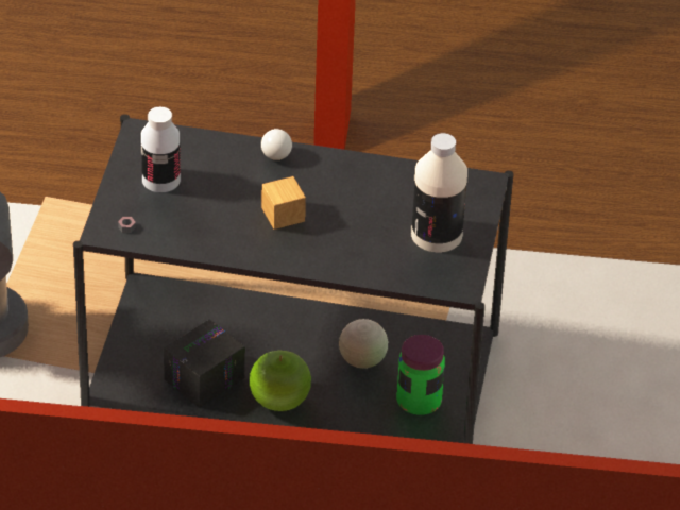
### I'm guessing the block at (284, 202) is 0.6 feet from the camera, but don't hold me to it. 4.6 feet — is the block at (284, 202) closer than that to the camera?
Nope.

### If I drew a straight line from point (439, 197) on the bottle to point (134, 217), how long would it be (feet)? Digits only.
1.3

